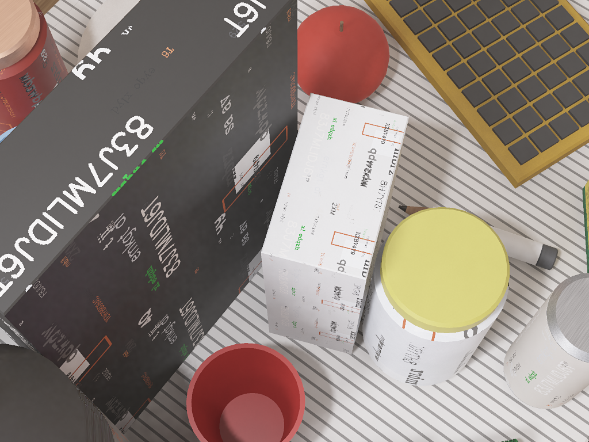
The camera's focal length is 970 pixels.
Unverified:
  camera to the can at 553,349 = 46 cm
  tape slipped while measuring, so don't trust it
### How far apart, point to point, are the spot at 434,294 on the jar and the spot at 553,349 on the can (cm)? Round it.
I'd say 8 cm.

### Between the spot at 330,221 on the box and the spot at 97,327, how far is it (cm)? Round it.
About 14 cm apart.

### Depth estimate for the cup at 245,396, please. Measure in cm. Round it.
Close to 66 cm.

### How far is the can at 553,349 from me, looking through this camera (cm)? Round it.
Somewhere near 55 cm.

